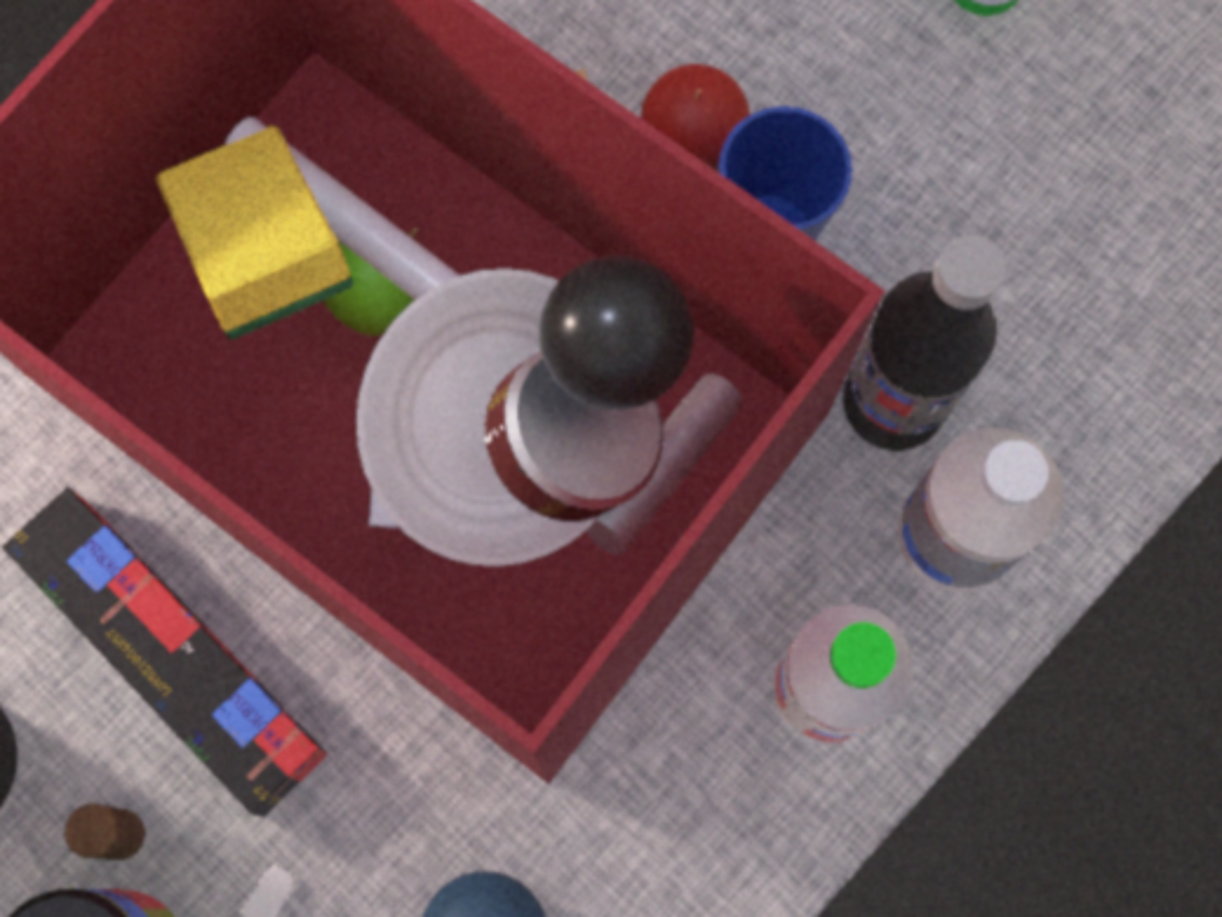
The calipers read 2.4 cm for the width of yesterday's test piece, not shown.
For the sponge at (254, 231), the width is 6.7 cm.
